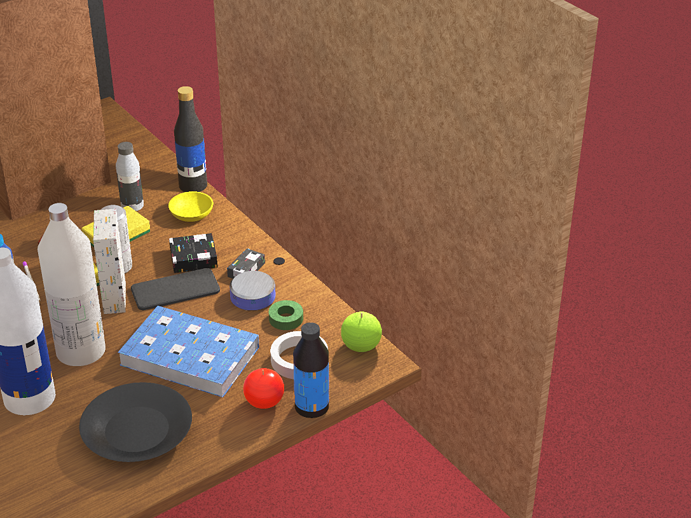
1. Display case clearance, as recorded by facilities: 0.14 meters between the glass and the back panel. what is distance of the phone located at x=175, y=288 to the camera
2.4 meters
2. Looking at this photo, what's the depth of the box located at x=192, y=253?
2.5 meters
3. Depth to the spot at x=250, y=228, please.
2.6 meters
